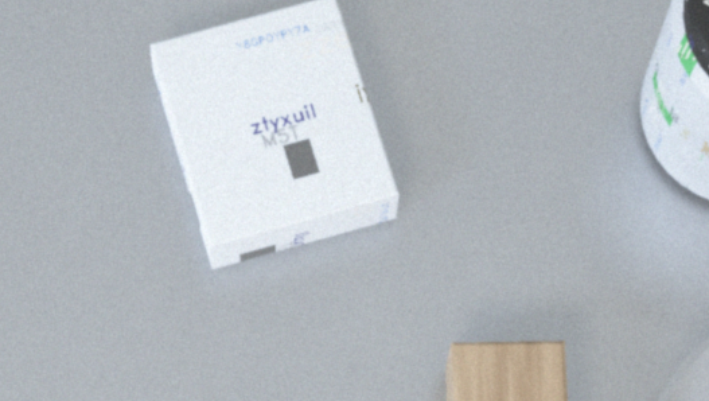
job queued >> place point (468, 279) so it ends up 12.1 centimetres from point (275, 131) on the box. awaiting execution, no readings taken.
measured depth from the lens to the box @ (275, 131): 102 centimetres
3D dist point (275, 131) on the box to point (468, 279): 9 centimetres
